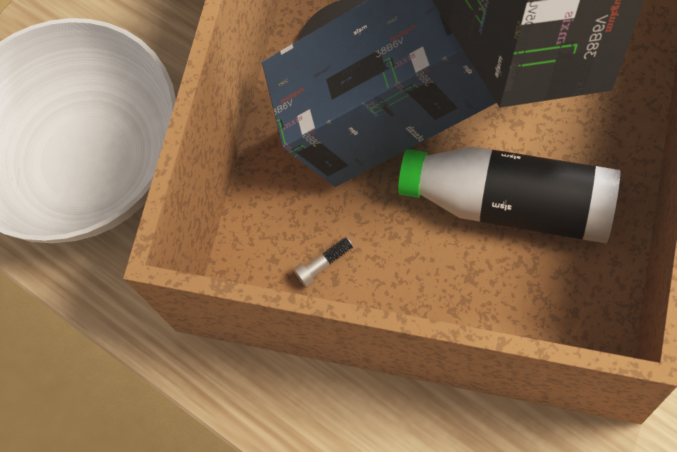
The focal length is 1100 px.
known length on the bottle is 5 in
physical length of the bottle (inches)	5
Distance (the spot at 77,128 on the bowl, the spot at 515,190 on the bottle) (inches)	12
